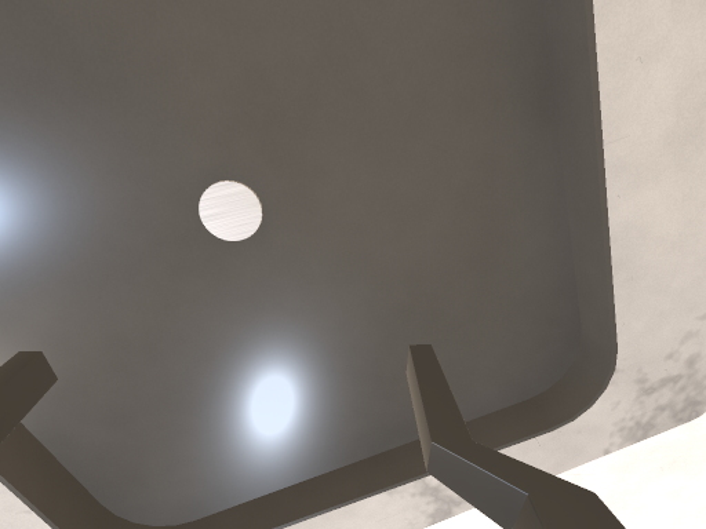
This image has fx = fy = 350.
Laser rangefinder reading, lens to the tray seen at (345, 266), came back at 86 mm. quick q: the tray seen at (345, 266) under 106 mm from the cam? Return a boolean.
True
